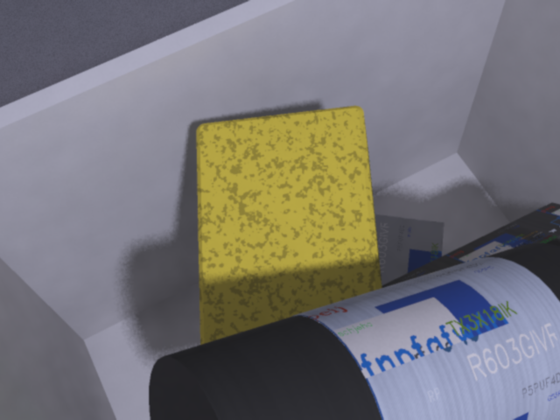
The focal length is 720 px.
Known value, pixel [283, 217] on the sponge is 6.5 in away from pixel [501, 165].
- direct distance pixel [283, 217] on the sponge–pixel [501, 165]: 6.5 in
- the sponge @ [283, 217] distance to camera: 7.8 in
